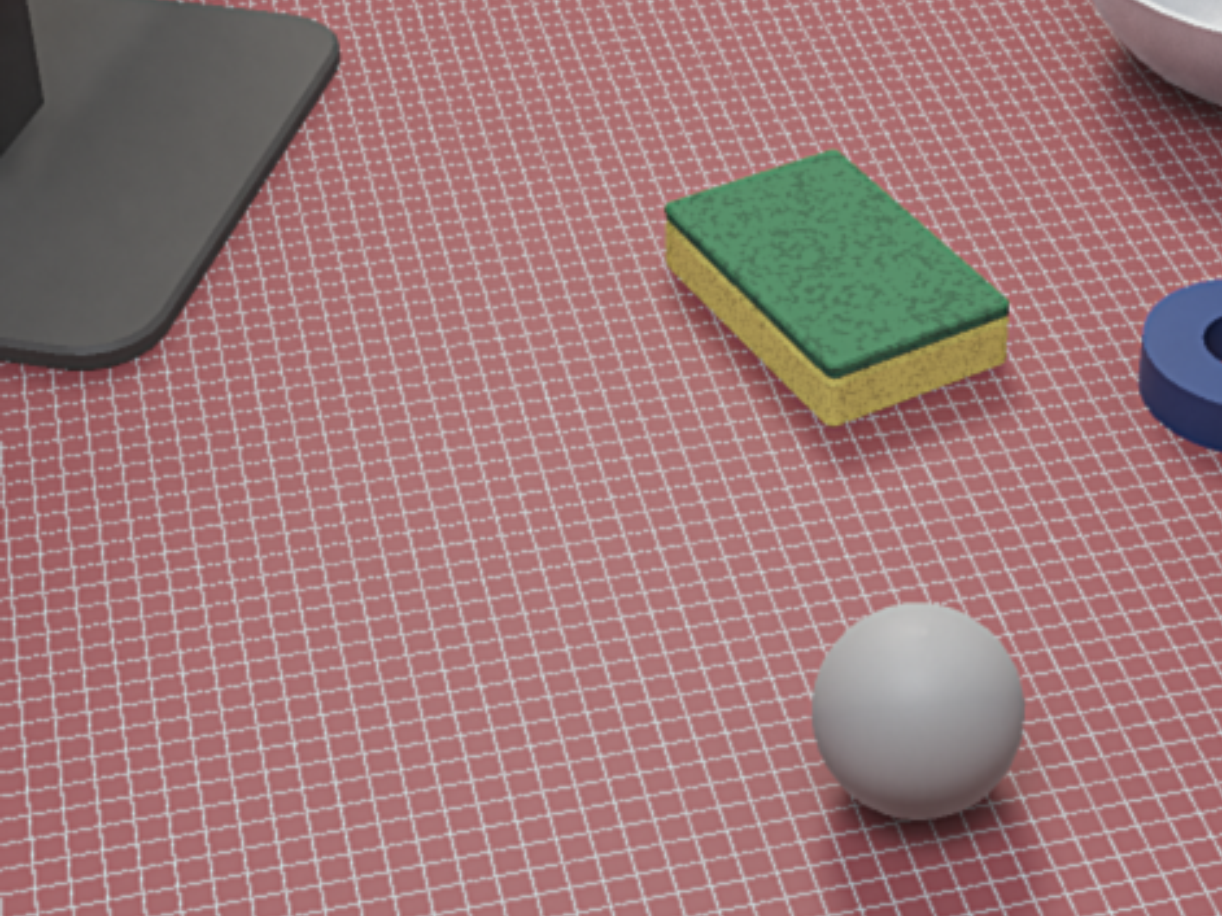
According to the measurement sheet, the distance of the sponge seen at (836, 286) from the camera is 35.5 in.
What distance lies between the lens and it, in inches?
35.5 in.
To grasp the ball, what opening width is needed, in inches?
~2.2 in.
